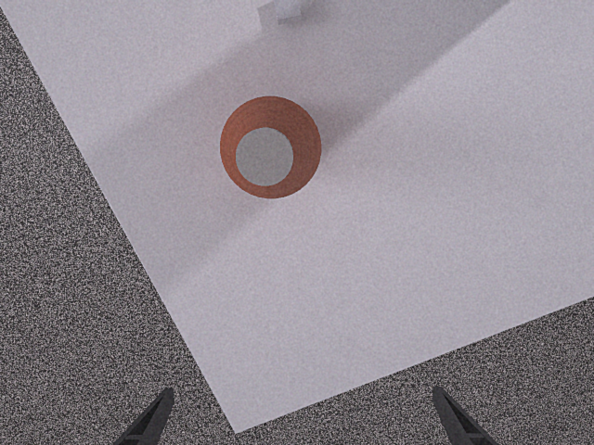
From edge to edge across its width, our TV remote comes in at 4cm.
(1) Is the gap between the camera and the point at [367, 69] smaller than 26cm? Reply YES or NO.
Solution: NO
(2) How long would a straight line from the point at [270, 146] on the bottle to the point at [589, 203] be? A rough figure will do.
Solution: 39cm
